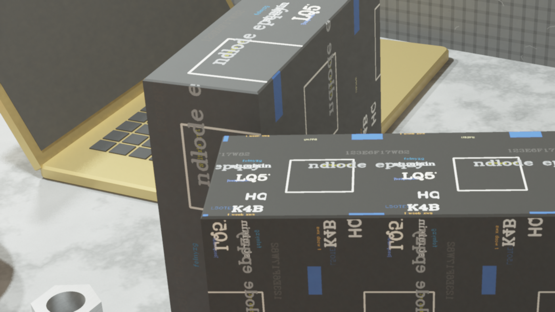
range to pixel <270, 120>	18.7 inches.
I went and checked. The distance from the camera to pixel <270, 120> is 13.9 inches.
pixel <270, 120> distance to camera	13.9 inches.
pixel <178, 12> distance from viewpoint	30.1 inches.
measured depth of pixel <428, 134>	12.6 inches.
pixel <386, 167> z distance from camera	11.9 inches.
